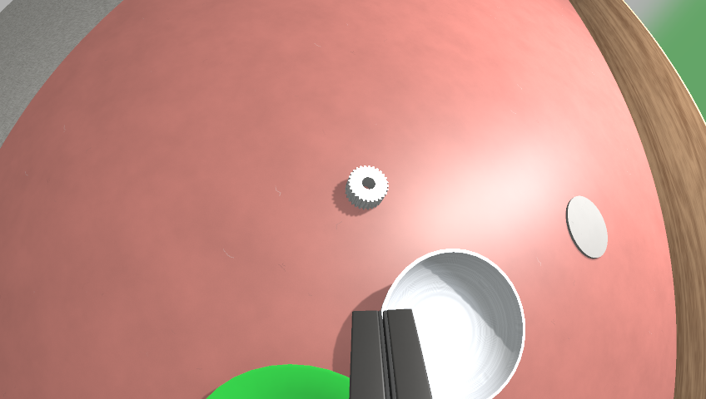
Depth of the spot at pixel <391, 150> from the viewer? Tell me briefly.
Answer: The camera is 33.1 cm from the spot at pixel <391, 150>.
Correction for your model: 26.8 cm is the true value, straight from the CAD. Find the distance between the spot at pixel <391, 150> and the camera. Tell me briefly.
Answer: 26.8 cm.
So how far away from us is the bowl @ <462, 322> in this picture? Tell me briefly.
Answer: The camera is 21.2 cm from the bowl @ <462, 322>.
